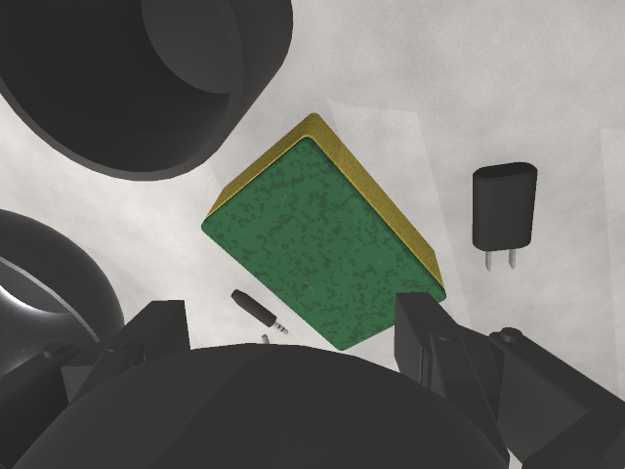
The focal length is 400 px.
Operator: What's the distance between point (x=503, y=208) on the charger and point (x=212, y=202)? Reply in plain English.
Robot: Roughly 16 cm in a straight line.
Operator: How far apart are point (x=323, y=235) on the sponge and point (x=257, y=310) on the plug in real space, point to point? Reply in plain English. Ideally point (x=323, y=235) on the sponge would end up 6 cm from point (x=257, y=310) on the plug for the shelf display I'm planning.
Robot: Straight line: 10 cm.
